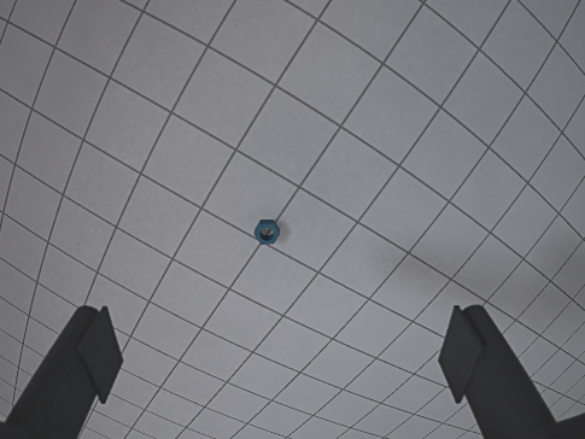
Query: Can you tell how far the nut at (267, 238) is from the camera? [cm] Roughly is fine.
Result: About 23cm.
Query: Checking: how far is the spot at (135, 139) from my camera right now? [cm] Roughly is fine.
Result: About 20cm.
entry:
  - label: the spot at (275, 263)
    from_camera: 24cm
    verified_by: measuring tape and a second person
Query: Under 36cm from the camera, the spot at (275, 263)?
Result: Yes.
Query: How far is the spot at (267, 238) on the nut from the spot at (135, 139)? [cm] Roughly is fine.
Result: About 9cm.
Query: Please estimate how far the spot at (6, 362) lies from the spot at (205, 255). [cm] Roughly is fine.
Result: About 25cm.
